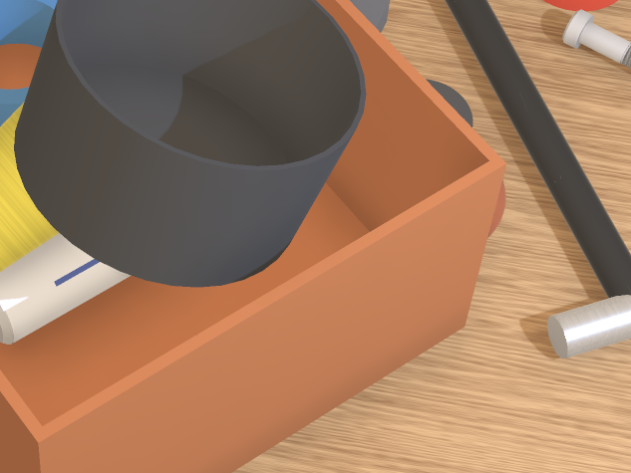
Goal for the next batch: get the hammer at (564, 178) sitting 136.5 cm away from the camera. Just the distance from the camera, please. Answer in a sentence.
The hammer at (564, 178) sits about 128.5 cm away.

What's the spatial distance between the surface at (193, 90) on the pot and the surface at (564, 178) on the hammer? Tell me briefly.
Just about 25.9 cm.

